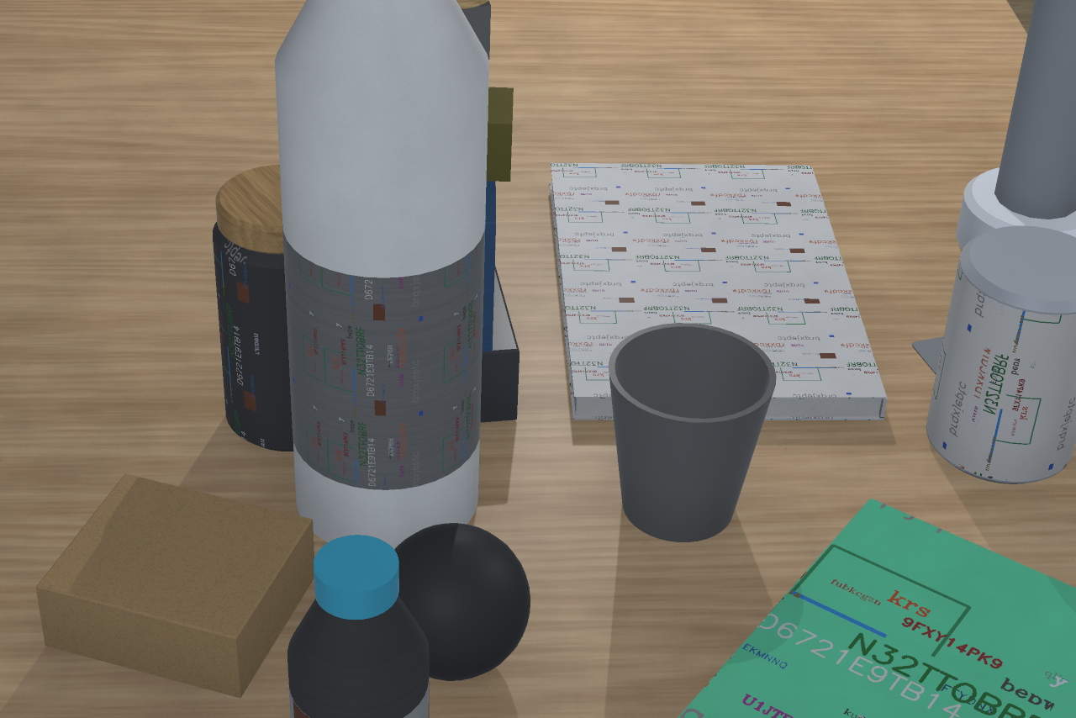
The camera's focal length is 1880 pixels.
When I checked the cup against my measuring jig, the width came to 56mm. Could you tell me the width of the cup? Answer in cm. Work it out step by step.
Actual span: about 5.6 cm (as stated)
There's nothing to calculate: the width is 5.6 cm.
